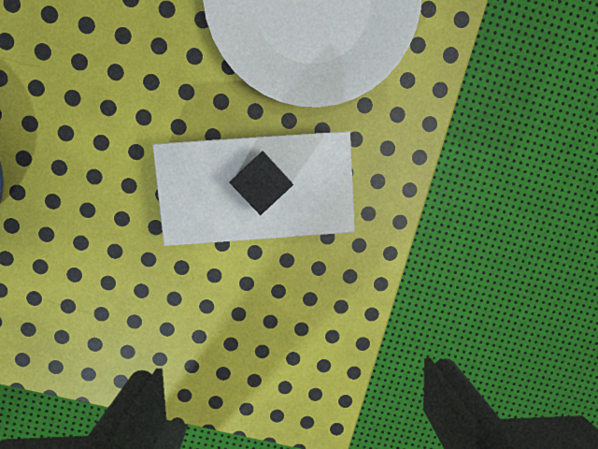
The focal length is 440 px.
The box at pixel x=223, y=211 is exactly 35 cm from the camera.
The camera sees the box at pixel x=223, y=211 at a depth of 35 cm.
